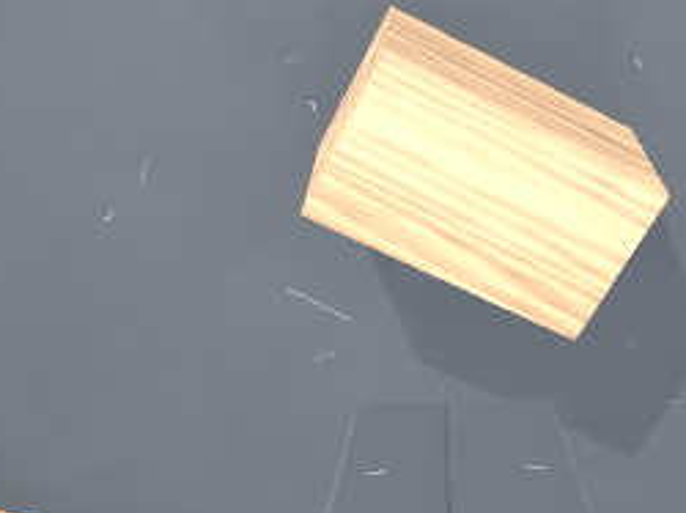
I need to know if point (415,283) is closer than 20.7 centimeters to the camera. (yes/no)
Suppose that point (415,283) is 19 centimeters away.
yes
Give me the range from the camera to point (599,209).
about 14.8 centimeters
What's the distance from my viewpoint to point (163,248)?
about 19 centimeters
